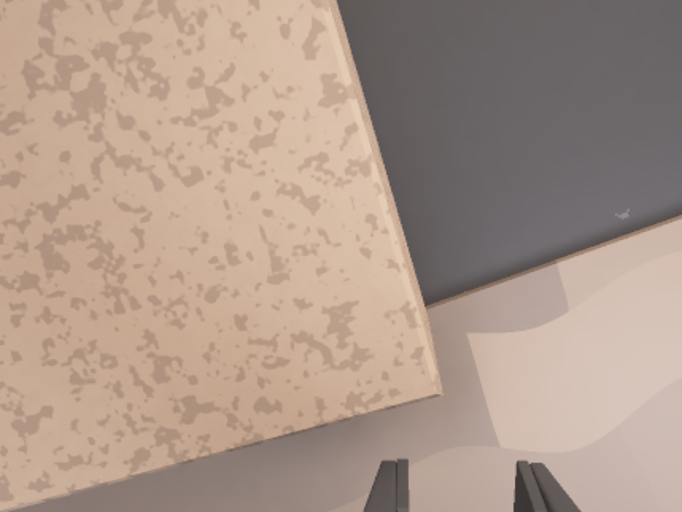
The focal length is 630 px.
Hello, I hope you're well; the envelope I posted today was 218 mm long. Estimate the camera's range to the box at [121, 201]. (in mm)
76 mm or so.
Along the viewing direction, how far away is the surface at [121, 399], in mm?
It's about 81 mm away.
